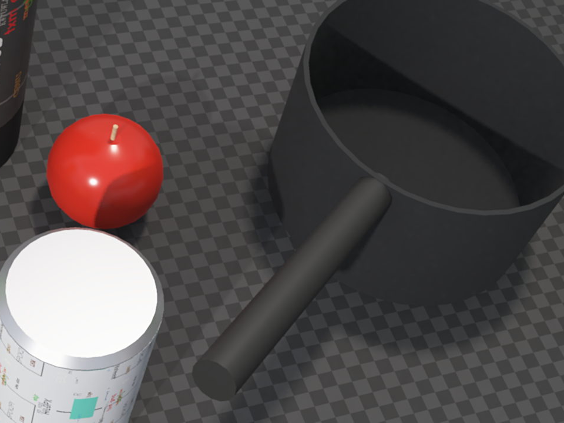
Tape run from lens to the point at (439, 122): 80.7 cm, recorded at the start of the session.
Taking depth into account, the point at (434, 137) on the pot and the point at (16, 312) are 34.1 cm apart.
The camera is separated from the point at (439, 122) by 80.7 cm.
